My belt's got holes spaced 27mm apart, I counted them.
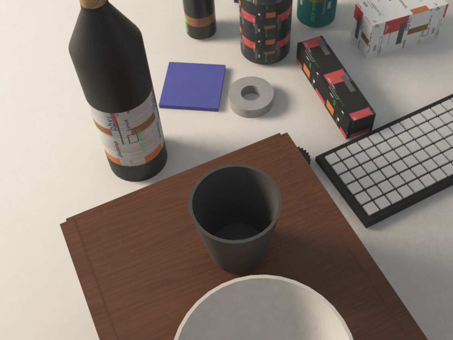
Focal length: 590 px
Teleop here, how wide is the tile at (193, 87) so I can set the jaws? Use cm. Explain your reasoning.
Depth ≈ 95.6 cm
Edges: (163, 84), (222, 88)
Size in pixels = √((222 - 163)² + (88 - 84)²) = 59 px
Physical size = depth · size in pixels / focal length = 95.6 · 59 / 590 = 9.6 cm
